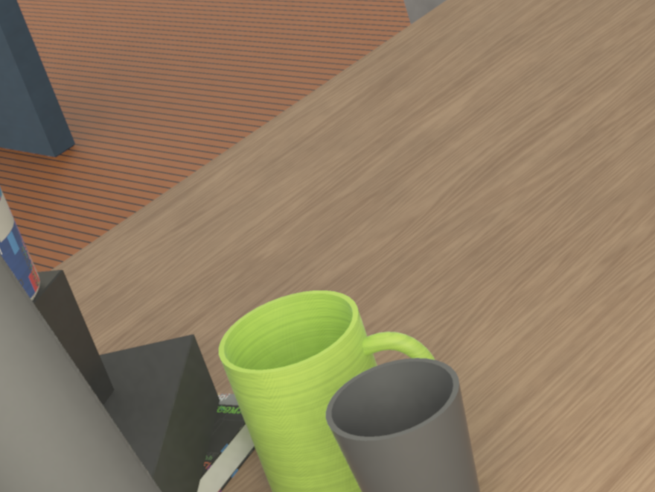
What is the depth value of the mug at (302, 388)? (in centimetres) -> about 89.3 cm
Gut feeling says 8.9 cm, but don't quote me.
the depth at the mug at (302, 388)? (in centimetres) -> about 89.3 cm
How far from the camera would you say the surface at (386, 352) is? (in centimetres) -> about 105.8 cm
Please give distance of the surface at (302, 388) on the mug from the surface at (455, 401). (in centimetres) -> about 12.1 cm
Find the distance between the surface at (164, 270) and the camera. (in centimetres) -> about 125.9 cm
